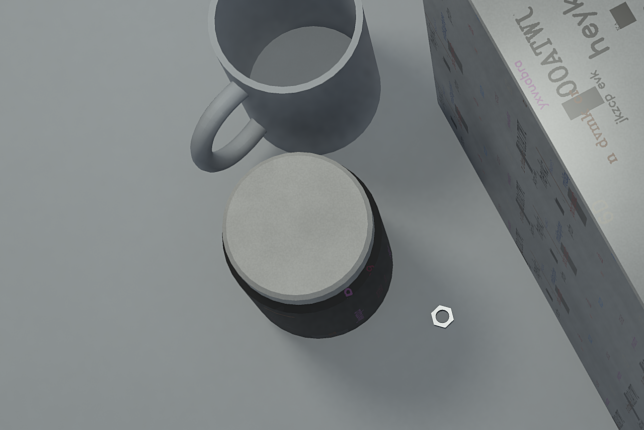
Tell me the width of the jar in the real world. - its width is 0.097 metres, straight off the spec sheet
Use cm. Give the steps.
True size ≈ 9.7 cm (from the question)
There's nothing to calculate: the width is 9.7 cm.
